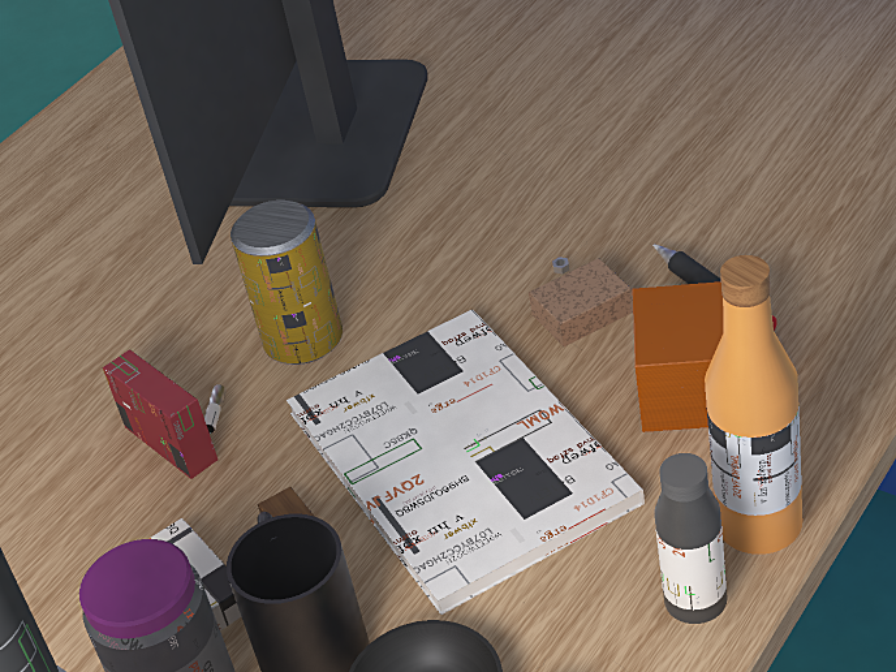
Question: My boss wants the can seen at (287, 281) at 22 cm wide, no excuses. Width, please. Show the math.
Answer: Distance from the camera ≈ 139.6 cm
Edge pixels: (248, 293), (327, 271)
Size in the image = sqrt((327 - 248)^2 + (293 - 271)^2) = 82 px
Focal length ≈ 1800 px
Real size = distance from the camera * size in the image / focal length = 139.6 * 82 / 1800 = 6.4 cm
